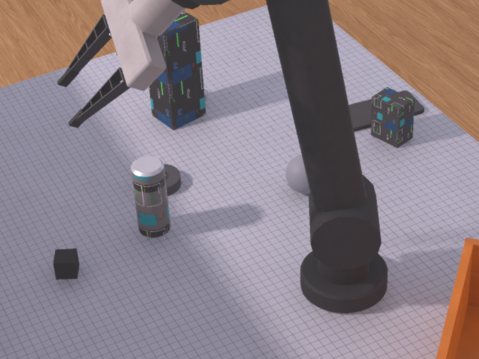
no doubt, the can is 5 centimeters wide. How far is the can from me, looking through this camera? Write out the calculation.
Physical size = 5.0 cm (given)
Edge pixels: (135, 199), (166, 195)
Size in the image = sqrt((166 - 135)^2 + (199 - 195)^2) = 31 px
Focal length: about 1210 px
Distance = focal length * physical size / size in the image = 1210 * 5.0 / 31 = 195.2 cm
